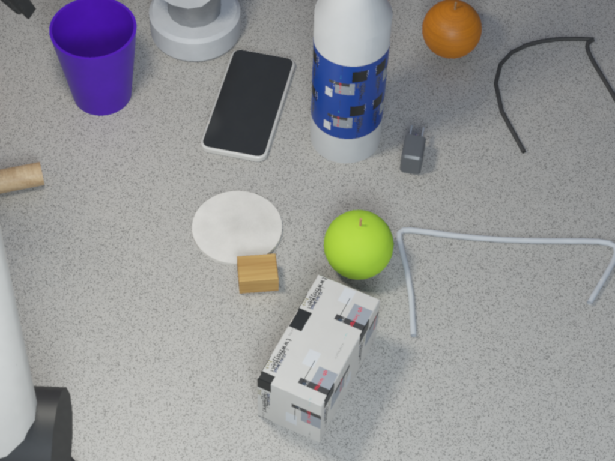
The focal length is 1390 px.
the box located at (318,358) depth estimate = 125 cm
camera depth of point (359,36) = 132 cm
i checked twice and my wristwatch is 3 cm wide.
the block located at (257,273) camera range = 136 cm
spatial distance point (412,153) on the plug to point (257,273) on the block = 22 cm
